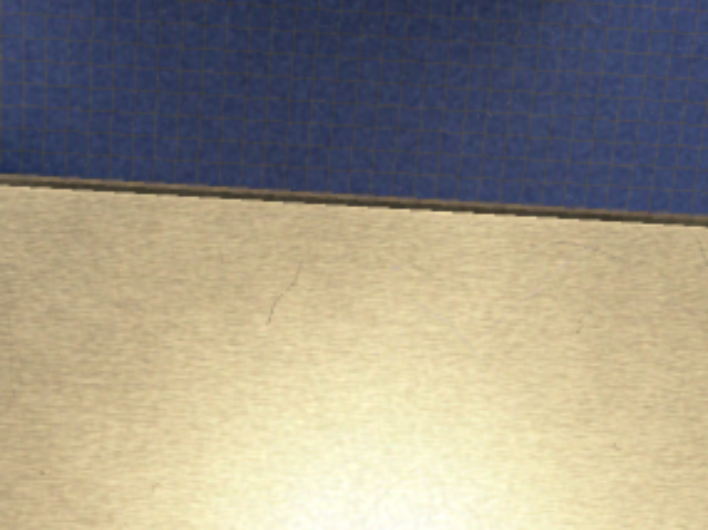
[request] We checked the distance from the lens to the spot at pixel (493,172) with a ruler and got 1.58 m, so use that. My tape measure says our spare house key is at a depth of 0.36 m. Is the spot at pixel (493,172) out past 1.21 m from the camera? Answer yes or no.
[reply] Yes.
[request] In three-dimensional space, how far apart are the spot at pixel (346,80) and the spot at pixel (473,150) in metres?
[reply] 0.29 m.
